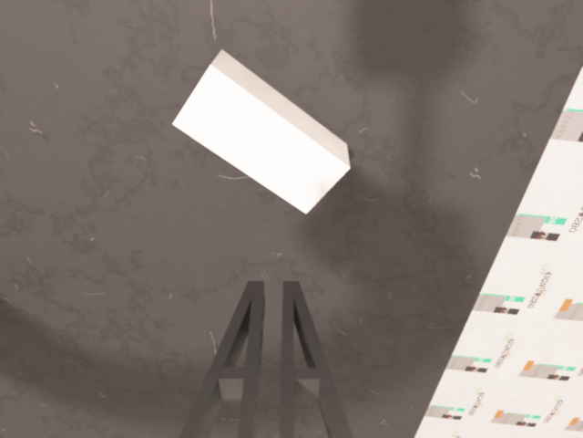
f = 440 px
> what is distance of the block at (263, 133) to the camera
0.22 metres
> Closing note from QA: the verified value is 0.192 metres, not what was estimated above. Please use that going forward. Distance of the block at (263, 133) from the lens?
0.192 metres
